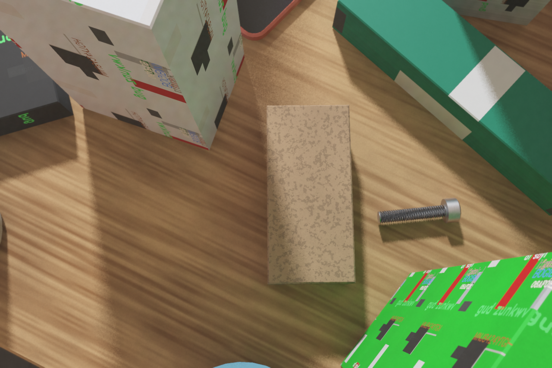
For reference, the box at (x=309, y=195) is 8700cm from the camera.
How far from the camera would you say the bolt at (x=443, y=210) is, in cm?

33.9cm

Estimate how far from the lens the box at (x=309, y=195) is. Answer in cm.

8700cm can't be right. It looks like about 31.7cm.

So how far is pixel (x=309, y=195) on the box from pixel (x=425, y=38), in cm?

12cm

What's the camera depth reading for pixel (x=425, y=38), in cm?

33.4cm

